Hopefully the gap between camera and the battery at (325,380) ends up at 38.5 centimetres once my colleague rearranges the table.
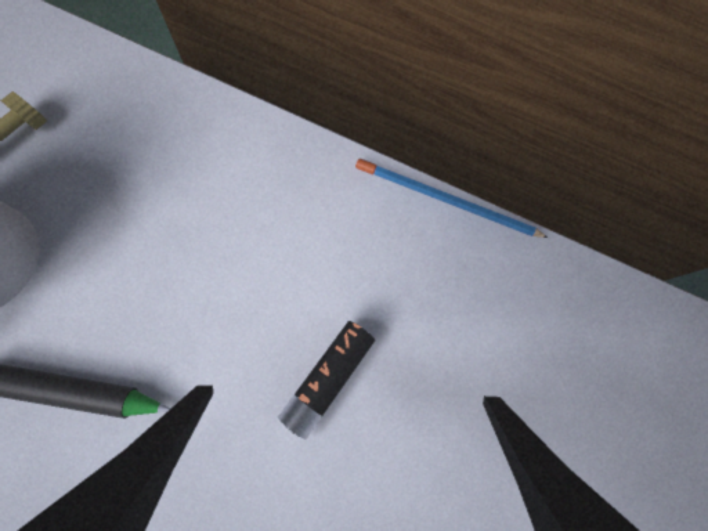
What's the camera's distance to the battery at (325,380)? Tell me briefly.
Estimated at 22.6 centimetres.
